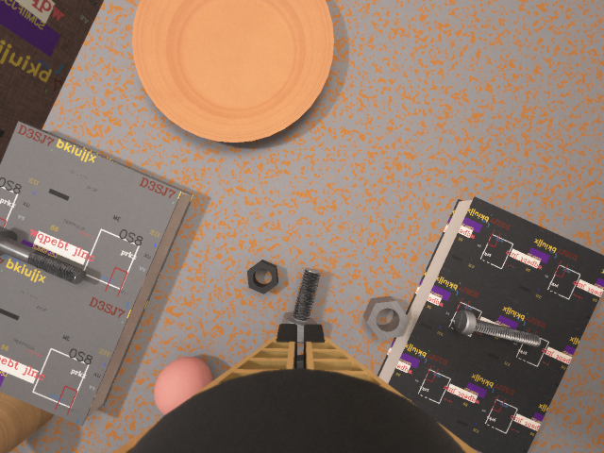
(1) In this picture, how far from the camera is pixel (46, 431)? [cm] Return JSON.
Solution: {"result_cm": 27}
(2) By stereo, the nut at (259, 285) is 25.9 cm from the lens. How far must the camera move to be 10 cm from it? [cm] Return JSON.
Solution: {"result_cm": 15.9}
